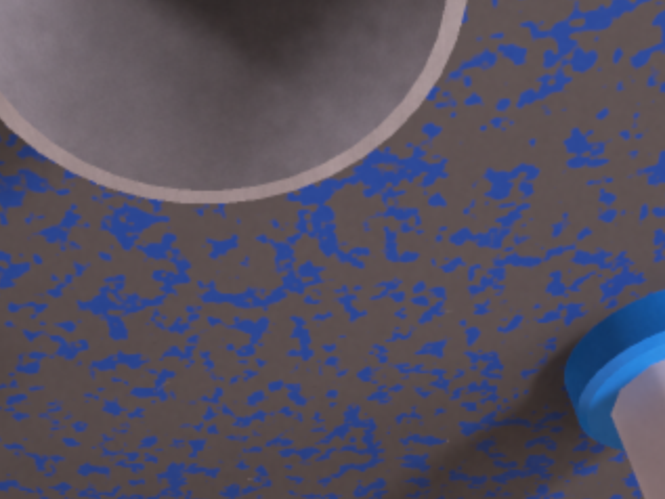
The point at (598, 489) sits 45.1cm from the camera.
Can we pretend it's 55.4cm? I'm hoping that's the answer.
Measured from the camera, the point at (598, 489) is 45.1cm away.
